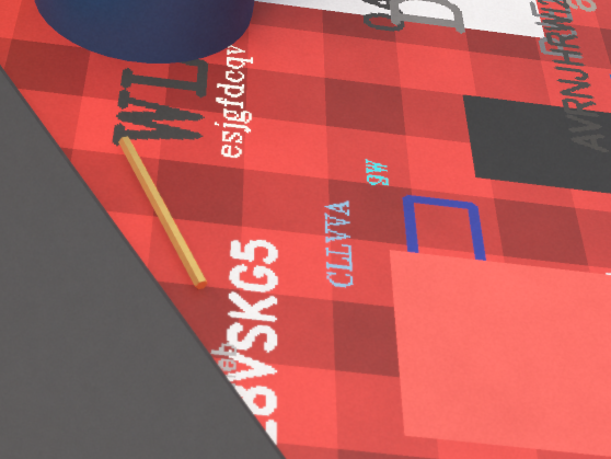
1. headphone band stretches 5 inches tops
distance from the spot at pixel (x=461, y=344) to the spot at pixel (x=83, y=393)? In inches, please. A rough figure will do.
The segment joining the spot at pixel (x=461, y=344) and the spot at pixel (x=83, y=393) has a length of 3 inches.
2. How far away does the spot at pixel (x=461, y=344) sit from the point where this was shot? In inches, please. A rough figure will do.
The range from the camera to the spot at pixel (x=461, y=344) is 12 inches.
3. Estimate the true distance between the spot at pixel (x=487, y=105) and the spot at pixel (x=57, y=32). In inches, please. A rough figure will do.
A string stretched from the spot at pixel (x=487, y=105) to the spot at pixel (x=57, y=32) would measure 5 inches.
